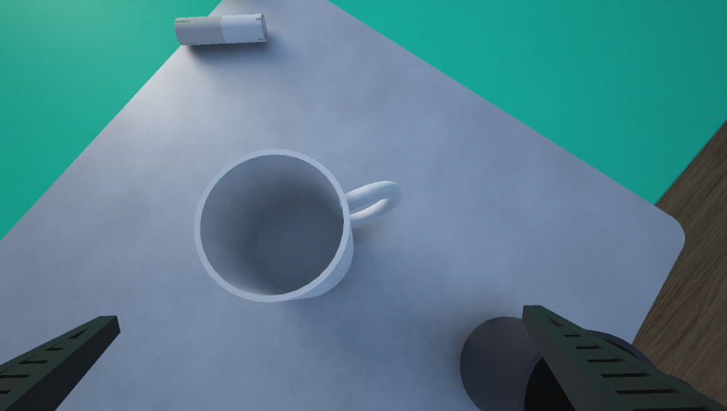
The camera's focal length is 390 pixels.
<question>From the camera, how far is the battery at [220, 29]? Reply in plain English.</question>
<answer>315 mm from the camera.</answer>
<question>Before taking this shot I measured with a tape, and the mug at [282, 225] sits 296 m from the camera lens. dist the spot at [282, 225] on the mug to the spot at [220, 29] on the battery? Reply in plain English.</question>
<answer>I get 167 mm.</answer>
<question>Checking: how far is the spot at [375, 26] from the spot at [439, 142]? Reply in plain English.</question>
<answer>roughly 118 mm</answer>
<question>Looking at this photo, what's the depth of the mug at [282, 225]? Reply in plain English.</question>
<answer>That 296 m doesn't fit this picture. I'd estimate 296 mm.</answer>
